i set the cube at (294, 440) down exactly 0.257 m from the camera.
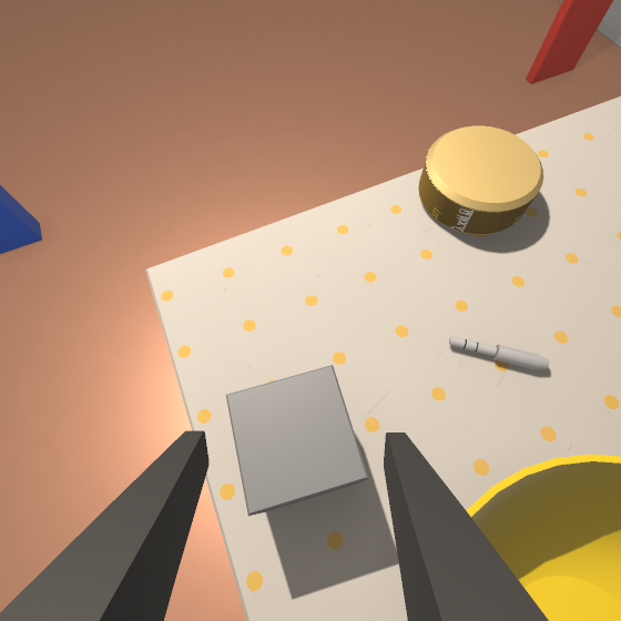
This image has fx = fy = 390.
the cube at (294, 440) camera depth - 0.257 m
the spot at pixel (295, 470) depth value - 0.249 m
